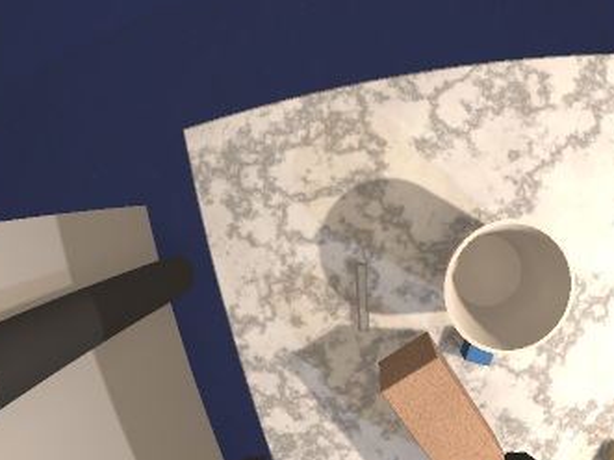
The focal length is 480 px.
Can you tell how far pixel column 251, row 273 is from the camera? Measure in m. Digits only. 0.385
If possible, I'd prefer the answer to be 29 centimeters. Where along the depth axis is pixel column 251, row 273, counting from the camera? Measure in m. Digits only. 0.385
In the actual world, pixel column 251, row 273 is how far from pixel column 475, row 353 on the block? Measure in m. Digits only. 0.19
